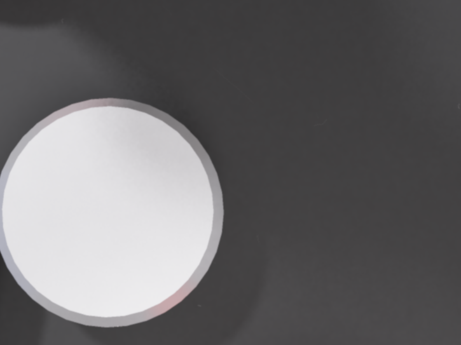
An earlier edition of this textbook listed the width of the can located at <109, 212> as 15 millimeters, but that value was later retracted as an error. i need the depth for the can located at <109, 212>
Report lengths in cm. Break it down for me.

Real span ≈ 8.4 cm
Edges: (27, 293), (189, 131)
Span in pixels = √((189 − 27)² + (293 − 131)²) = 229 px
Focal length ≈ 730 px
Depth = focal length × real span ÷ span in pixels = 730 × 8.4 ÷ 229 = 26.8 cm
